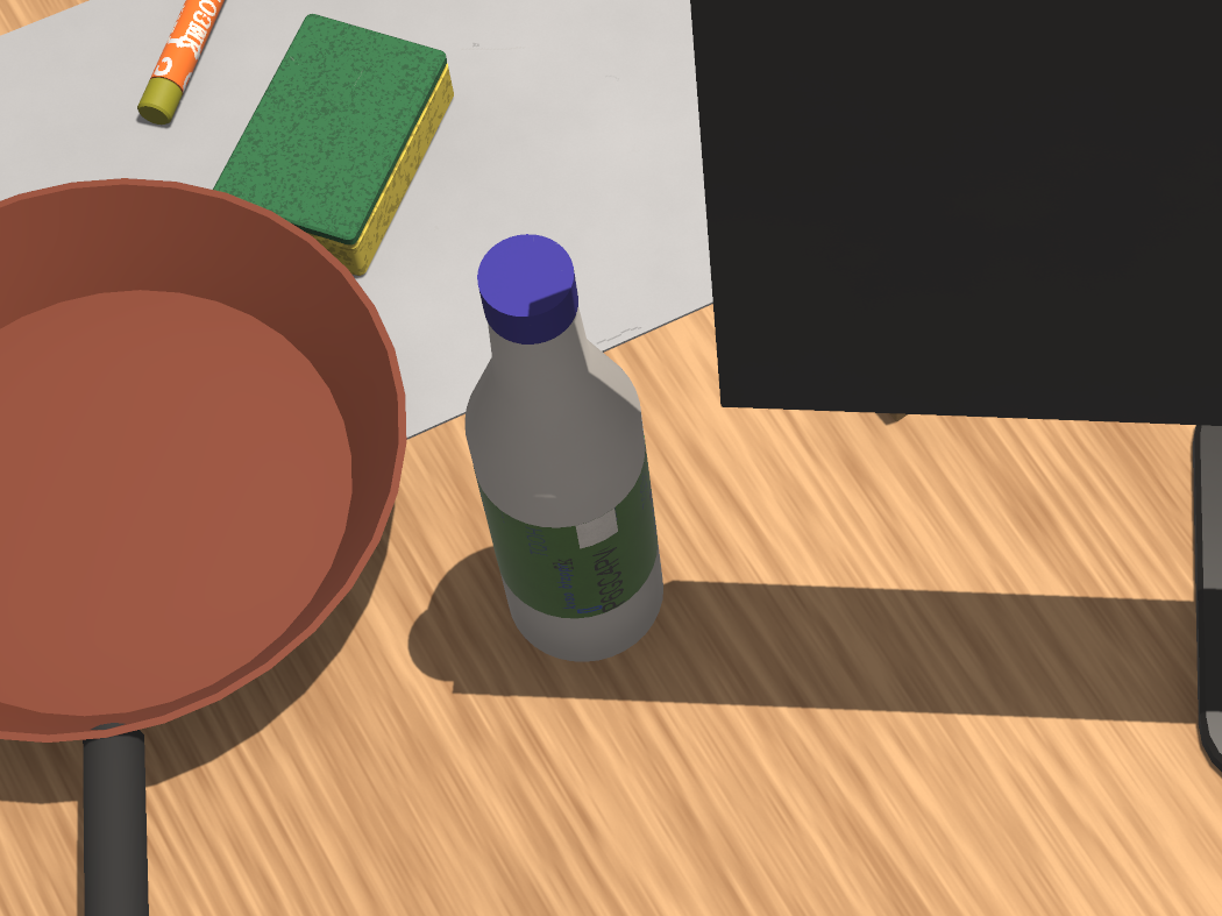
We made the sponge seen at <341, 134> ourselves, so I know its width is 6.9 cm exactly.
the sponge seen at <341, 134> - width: 6.9 cm
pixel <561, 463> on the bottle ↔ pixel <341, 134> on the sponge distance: 26.7 cm
